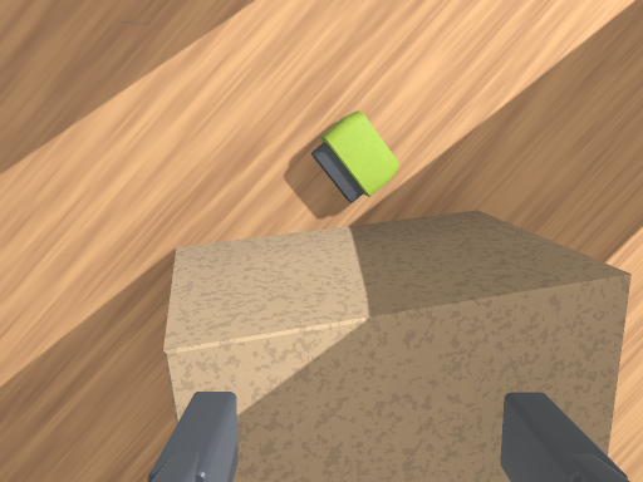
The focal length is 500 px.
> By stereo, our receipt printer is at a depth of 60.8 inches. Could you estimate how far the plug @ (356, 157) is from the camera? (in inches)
About 8.1 inches from the camera.
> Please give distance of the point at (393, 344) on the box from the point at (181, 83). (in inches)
Approximately 5.1 inches.
